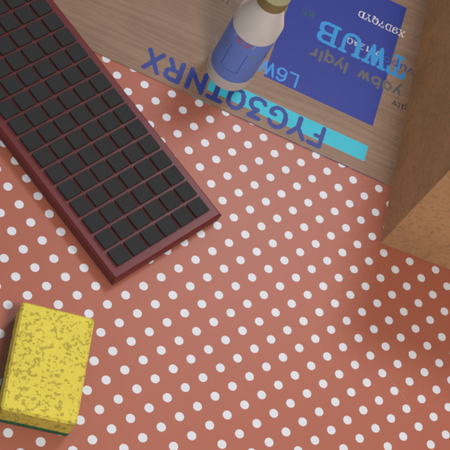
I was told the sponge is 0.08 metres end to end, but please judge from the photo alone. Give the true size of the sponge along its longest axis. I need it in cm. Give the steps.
Distance: about 124.1 cm
Edges: (33, 429), (57, 310)
Apparent span = sqrt((57 - 33)^2 + (429 - 310)^2) = 121 px
Focal length: about 1470 px
Real span = distance * apparent span / focal length = 124.1 * 121 / 1470 = 10.2 cm
